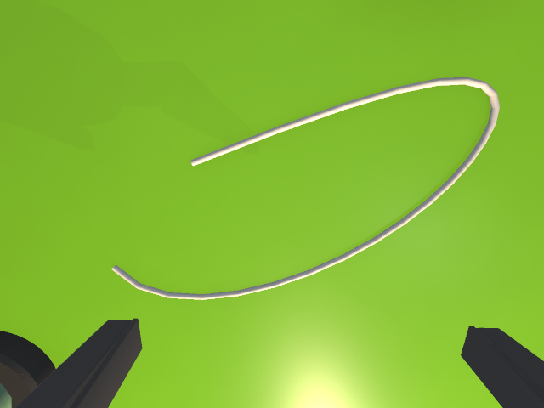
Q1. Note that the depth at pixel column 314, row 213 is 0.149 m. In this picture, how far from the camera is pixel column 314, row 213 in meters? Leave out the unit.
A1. 0.149

